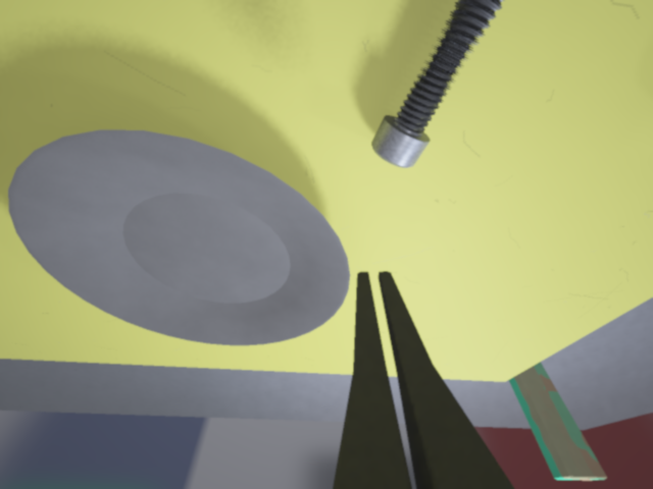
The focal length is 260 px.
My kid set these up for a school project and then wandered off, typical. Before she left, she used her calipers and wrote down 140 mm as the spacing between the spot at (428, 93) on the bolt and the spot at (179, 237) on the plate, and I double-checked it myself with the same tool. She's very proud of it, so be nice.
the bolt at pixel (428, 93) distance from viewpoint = 85 mm
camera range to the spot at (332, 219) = 139 mm
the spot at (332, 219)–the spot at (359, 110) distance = 56 mm
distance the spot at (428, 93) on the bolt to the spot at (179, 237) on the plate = 140 mm
